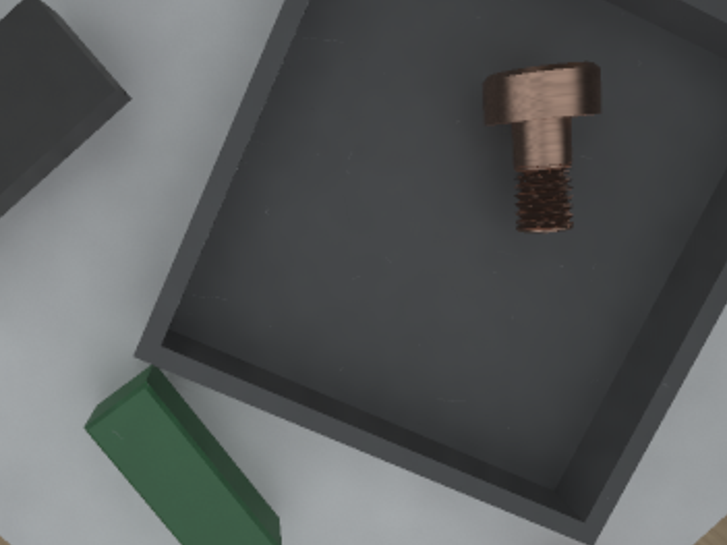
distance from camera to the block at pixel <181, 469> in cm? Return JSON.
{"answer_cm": 20}

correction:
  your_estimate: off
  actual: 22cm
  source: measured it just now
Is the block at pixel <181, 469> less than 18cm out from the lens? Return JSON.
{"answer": false}

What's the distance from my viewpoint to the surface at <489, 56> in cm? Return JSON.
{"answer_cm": 24}

